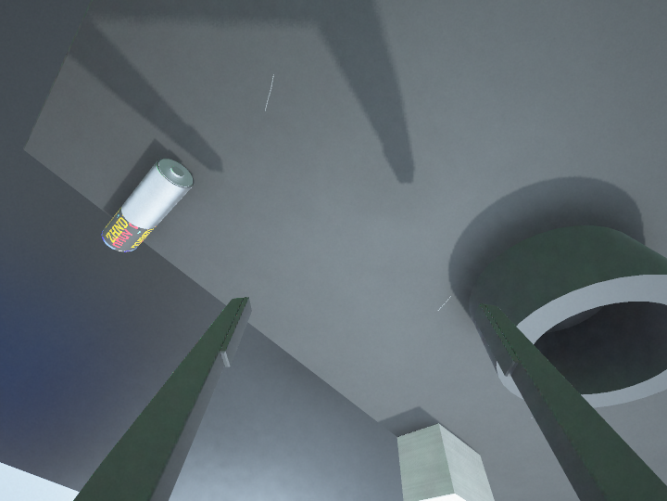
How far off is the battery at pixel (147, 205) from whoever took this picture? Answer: It's roughly 156 millimetres from the lens.
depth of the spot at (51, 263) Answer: Around 1195 millimetres.
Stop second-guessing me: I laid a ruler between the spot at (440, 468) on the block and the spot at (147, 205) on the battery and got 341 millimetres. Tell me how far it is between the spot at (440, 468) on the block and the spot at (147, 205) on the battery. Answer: Using the given value, 341 millimetres.
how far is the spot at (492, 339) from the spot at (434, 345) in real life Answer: It comes to 137 millimetres.
